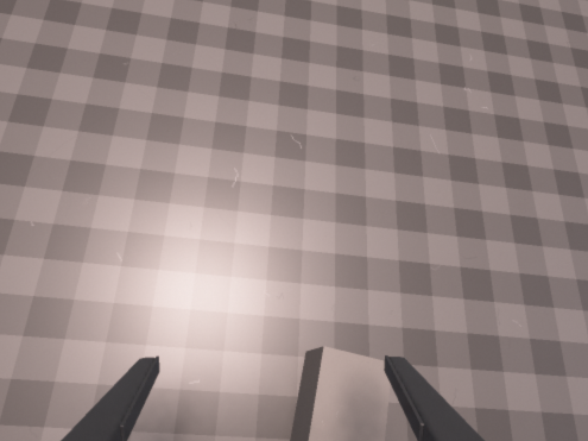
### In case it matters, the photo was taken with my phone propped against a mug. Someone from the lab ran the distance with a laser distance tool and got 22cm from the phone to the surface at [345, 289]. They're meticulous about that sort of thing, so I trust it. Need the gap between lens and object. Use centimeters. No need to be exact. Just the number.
22

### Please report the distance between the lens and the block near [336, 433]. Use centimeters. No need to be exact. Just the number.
16

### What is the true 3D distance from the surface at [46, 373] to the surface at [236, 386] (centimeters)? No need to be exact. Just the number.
8

